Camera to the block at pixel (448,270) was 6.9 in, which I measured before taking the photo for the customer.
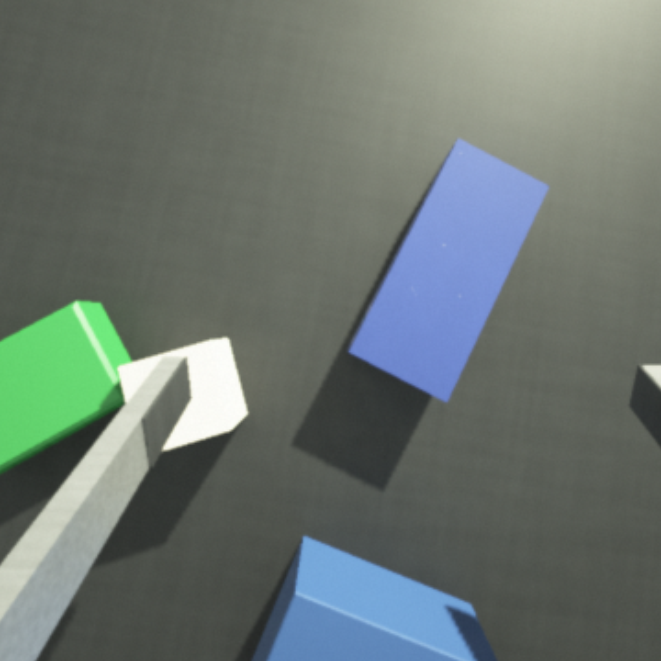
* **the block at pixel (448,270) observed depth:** 6.9 in.
